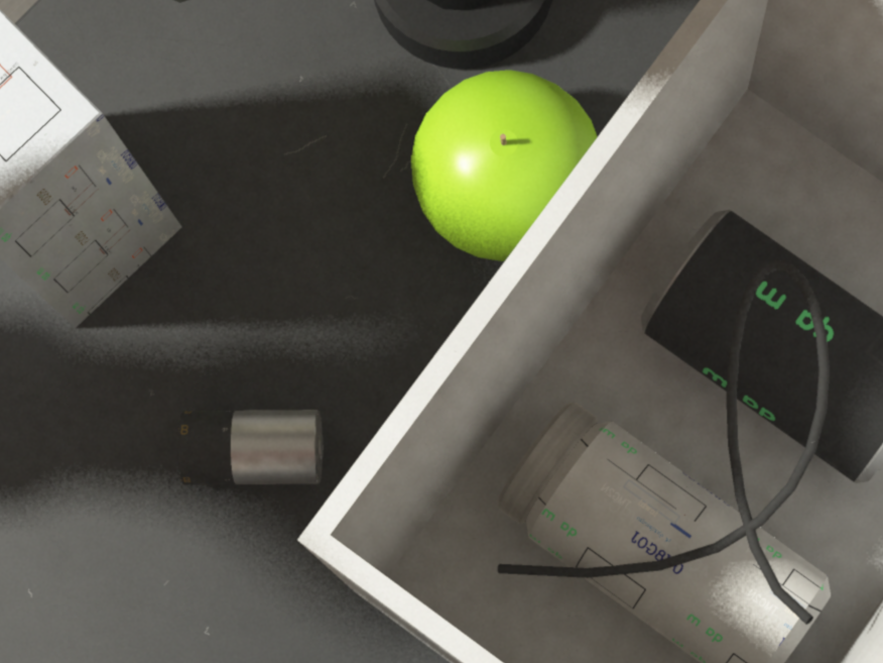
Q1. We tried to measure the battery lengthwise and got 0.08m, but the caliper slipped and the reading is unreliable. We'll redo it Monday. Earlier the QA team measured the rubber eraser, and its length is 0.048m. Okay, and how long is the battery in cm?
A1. 6.4 cm

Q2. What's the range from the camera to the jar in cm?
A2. 103.8 cm

